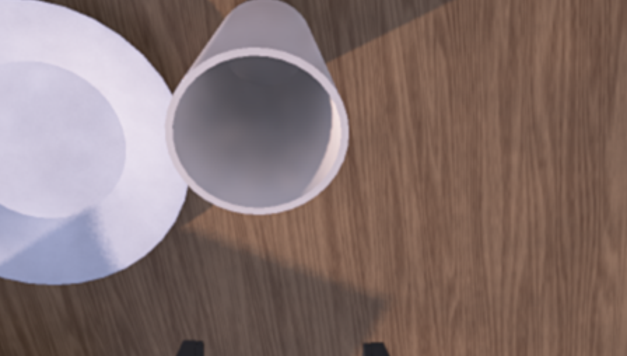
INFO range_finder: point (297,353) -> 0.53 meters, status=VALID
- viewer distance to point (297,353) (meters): 0.53
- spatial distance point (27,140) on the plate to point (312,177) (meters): 0.211
